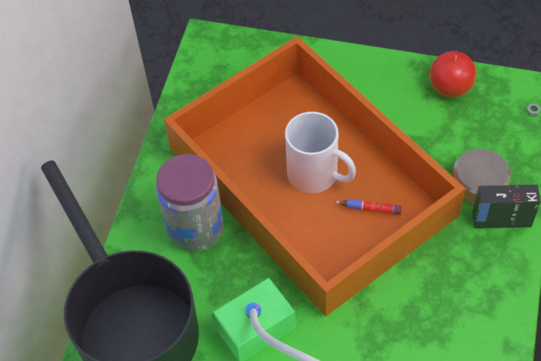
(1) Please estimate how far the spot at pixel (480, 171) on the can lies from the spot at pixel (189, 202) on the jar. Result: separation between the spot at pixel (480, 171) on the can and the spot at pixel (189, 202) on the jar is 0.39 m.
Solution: 0.39 m
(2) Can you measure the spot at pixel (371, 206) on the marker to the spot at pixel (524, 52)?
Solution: 1.32 m
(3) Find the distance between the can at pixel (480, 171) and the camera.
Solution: 1.26 m
